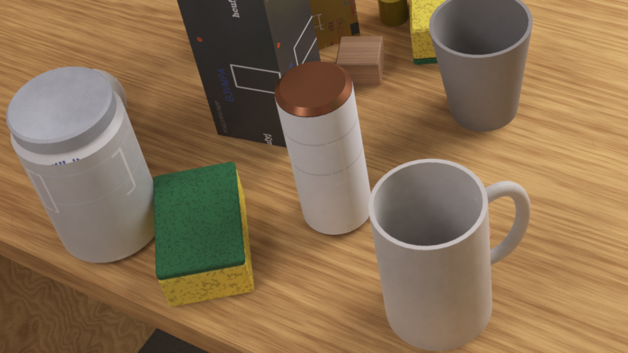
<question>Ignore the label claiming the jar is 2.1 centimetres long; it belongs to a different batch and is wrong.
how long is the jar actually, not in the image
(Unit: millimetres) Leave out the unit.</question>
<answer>150</answer>
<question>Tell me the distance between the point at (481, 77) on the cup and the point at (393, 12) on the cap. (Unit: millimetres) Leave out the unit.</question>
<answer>167</answer>
